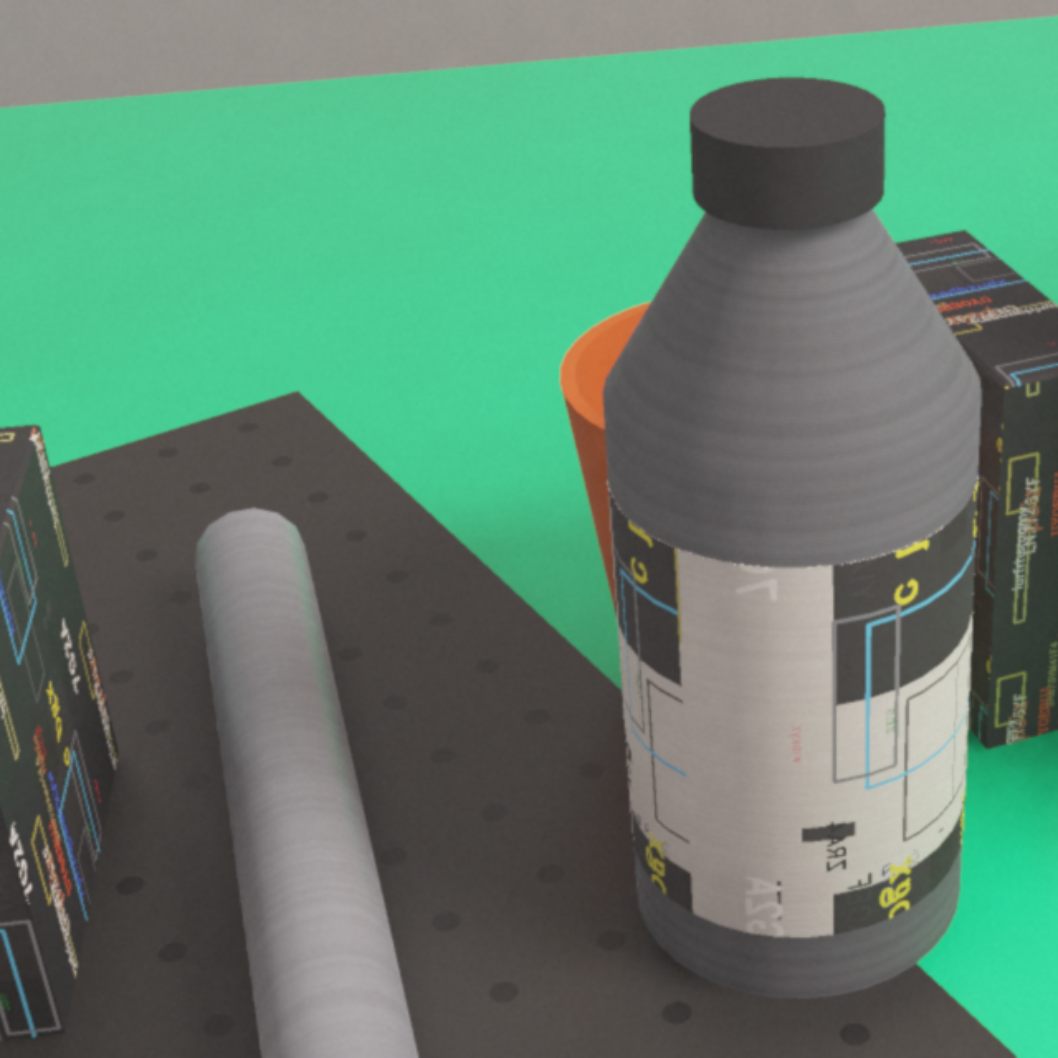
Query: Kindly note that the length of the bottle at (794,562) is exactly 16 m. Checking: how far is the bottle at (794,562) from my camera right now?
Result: Around 31.5 cm.
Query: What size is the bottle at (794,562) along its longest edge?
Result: It looks closer to 16.2 cm, so I'd double-check that 16 m.
